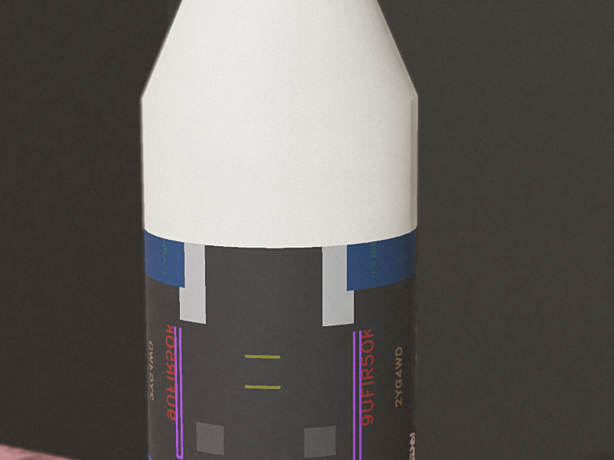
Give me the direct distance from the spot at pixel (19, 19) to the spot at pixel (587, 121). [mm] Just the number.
2371

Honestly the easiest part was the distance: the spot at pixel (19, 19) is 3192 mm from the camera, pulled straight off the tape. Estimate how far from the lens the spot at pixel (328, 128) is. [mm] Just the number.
447

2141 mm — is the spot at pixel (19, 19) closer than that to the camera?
no

